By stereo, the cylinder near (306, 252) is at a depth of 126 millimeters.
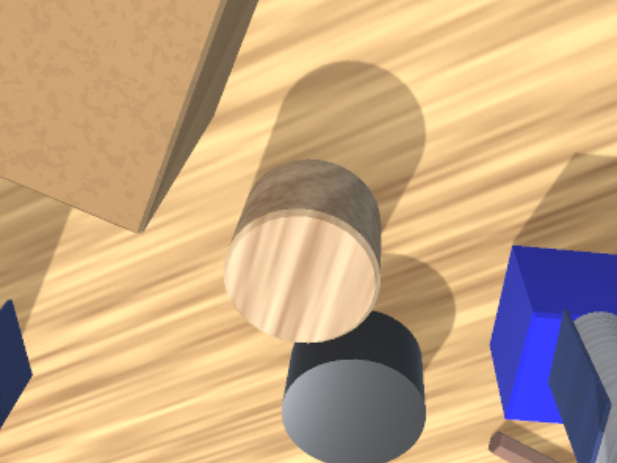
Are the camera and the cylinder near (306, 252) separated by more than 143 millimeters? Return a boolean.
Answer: False
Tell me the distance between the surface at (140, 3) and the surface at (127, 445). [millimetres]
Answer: 133
